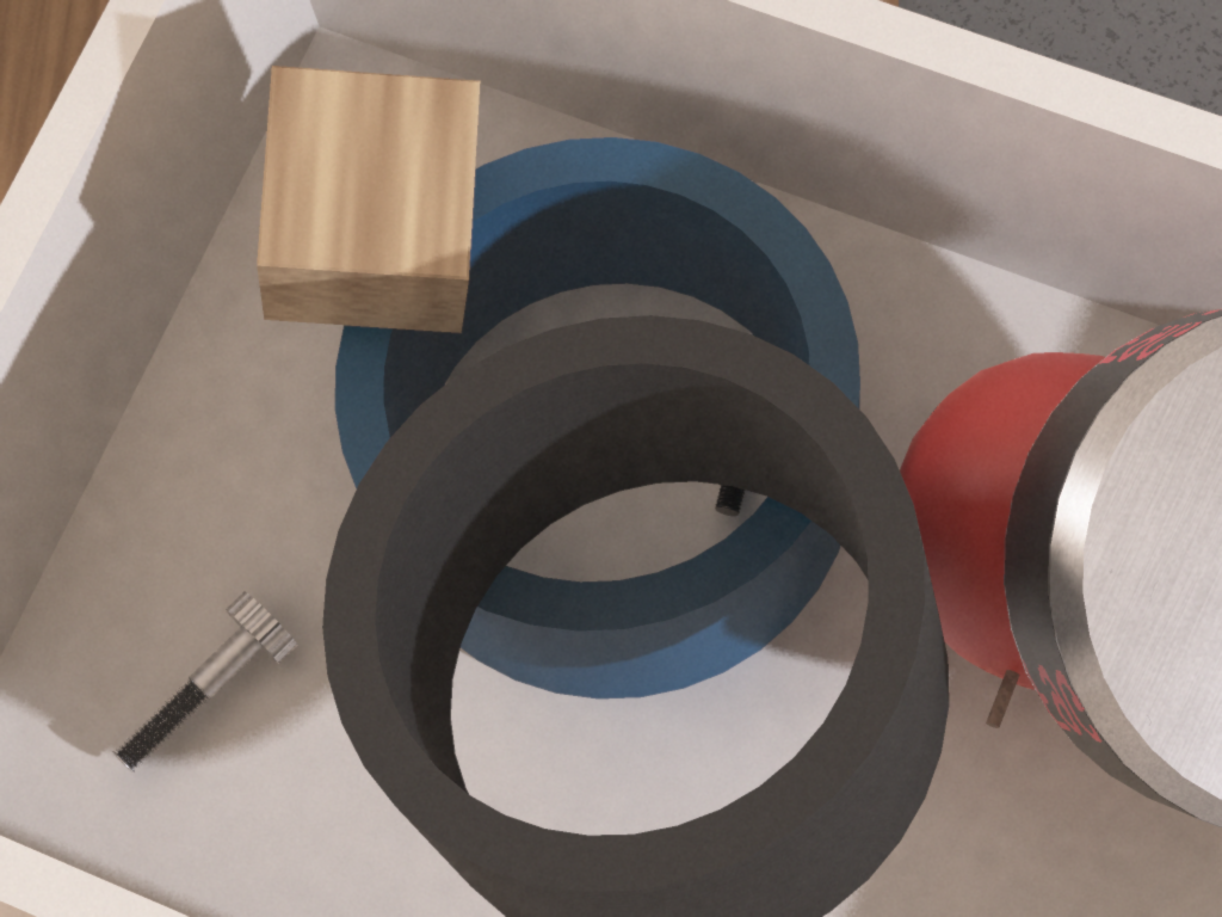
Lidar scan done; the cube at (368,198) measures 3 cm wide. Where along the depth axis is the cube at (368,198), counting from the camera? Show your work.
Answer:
Actual size ~ 3.0 cm (your figure)
Endpoints: (263, 192), (471, 207)
Apparent size = sqrt((471 - 263)**2 + (207 - 192)**2) = 209 px
Focal length ~ 2680 px
Depth = focal length * actual size / apparent size = 2680 * 3.0 / 209 = 38.5 cm
